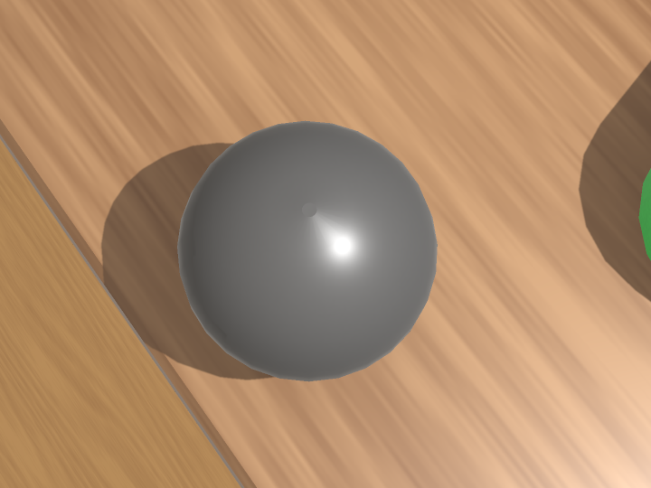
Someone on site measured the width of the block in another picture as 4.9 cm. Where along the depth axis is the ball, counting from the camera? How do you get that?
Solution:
Physical size ≈ 4.8 cm
Edges: (185, 291), (429, 210)
Size in the image = √((429 − 185)² + (291 − 210)²) = 257 px
Focal length ≈ 1160 px
Distance from the camera = focal length × physical size ÷ size in the image = 1160 × 4.8 ÷ 257 = 21.7 cm
